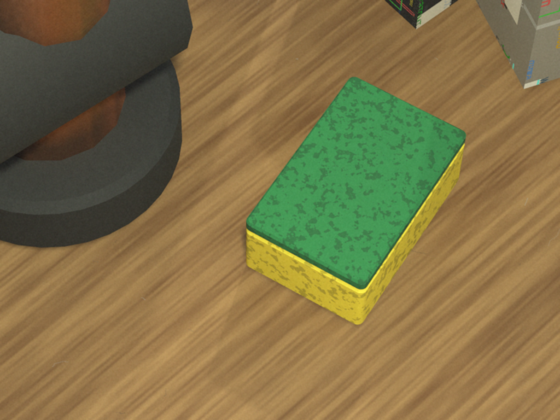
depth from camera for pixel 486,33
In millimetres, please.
902

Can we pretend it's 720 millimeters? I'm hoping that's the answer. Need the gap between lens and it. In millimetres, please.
902

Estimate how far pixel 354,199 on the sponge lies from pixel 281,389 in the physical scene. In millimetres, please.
85

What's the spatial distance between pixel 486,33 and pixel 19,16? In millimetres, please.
260

